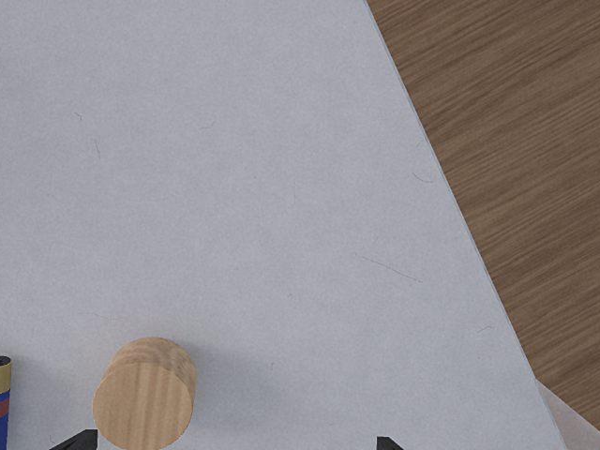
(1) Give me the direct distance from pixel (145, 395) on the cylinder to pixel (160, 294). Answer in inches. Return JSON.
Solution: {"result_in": 1.7}
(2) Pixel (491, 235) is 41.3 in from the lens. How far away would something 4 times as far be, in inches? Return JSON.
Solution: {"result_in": 165.2}
